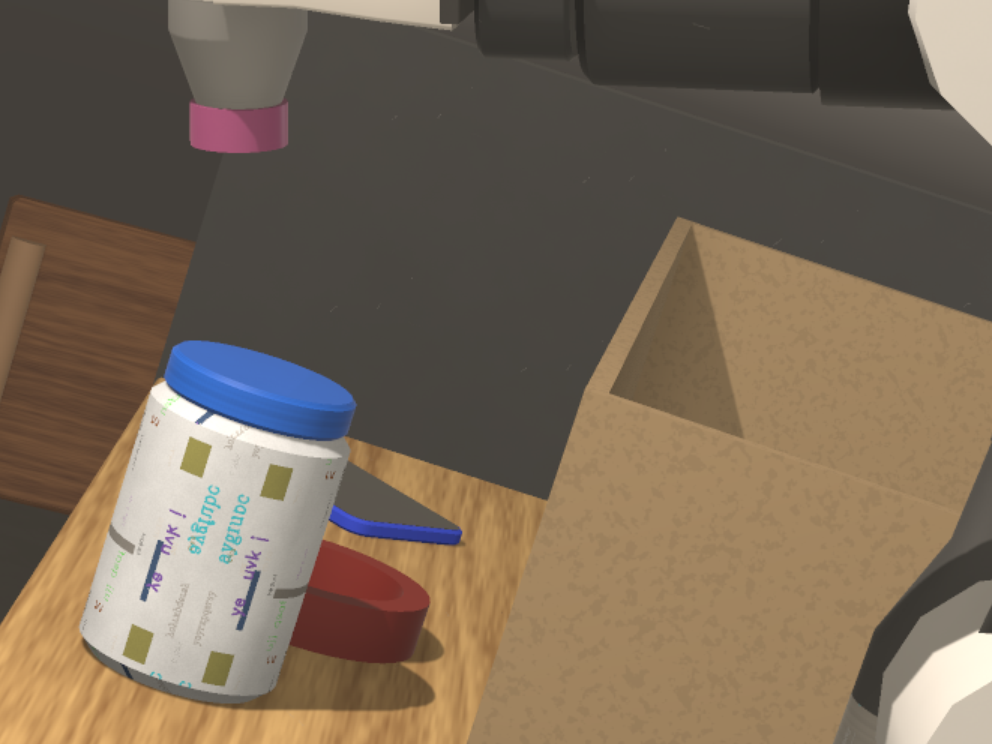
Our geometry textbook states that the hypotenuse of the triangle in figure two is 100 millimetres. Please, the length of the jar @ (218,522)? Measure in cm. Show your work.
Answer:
Depth ≈ 137.8 cm
Edges: (167, 692), (270, 356)
Apparent span = √((270 − 167)² + (692 − 356)²) = 351 px
Focal length ≈ 3540 px
Actual span = depth × apparent span ÷ focal length = 137.8 × 351 ÷ 3540 = 13.7 cm
